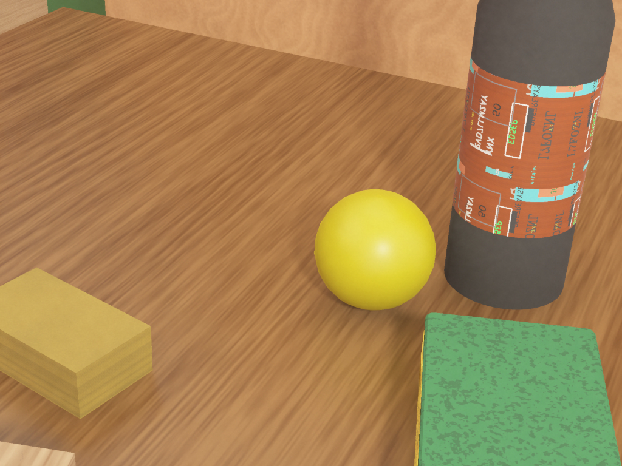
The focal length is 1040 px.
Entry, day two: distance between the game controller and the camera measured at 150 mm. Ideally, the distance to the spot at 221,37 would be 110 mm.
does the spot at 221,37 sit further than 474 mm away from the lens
Yes
